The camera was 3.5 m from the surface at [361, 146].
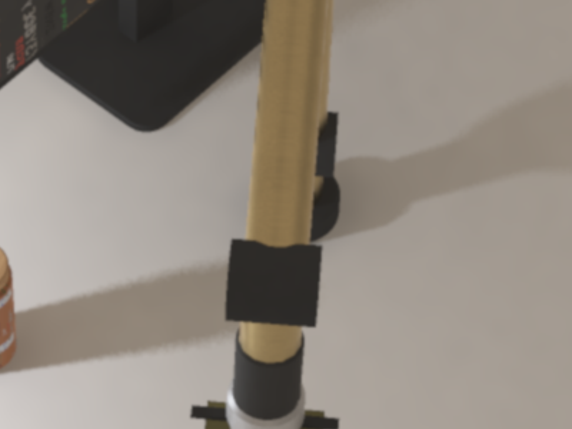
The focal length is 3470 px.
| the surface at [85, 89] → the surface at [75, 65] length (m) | 0.03 |
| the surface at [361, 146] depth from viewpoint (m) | 3.5 |
